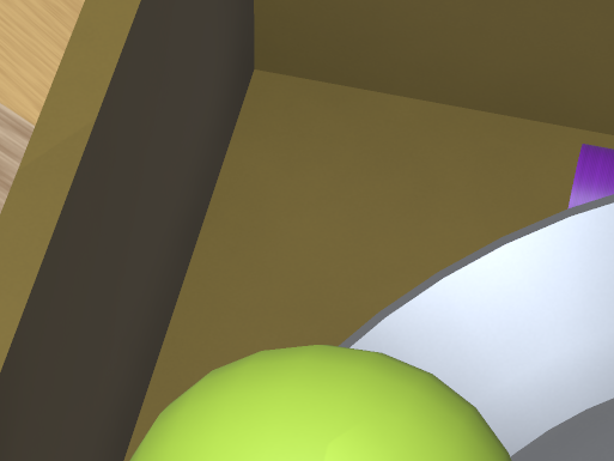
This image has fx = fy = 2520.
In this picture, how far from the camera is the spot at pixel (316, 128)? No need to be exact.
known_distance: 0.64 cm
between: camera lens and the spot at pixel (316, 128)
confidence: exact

I think there's been a mix-up: it looks like 63 cm, not 0.64 cm.

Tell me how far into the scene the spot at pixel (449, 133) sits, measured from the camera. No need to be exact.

About 63 cm

